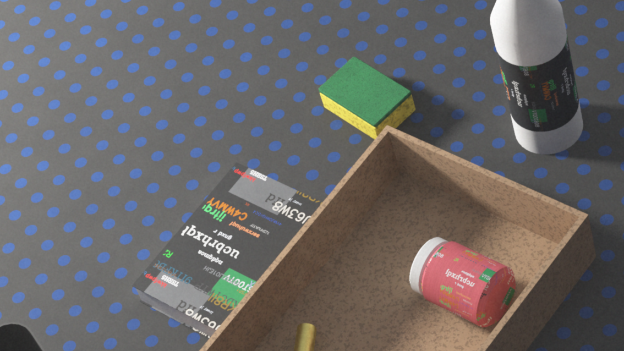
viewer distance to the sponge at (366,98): 2.34 m
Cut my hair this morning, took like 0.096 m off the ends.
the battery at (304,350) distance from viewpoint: 2.16 m
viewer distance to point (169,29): 2.52 m
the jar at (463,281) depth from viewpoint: 2.11 m
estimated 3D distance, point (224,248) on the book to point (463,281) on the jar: 0.29 m
